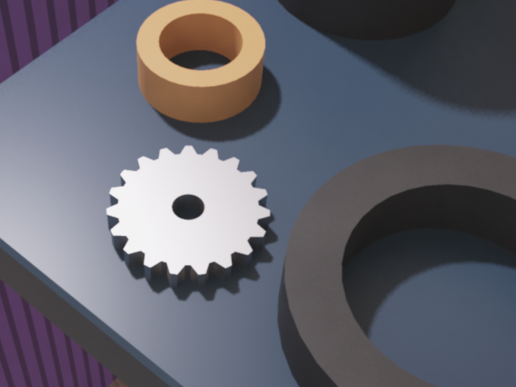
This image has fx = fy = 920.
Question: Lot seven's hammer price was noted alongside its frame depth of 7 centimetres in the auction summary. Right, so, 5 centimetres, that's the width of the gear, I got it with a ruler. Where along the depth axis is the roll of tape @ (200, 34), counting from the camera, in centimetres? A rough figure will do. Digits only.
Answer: 34

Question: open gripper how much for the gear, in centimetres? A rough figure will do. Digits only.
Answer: 5

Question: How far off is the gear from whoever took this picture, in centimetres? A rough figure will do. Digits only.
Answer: 28

